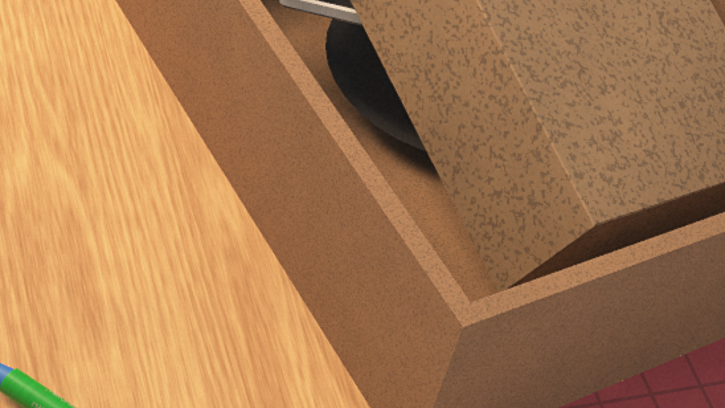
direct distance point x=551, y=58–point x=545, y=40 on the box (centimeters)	1.1
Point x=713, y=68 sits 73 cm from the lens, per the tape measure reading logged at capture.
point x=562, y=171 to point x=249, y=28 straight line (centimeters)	17.2
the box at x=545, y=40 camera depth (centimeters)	66.8
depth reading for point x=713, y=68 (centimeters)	73
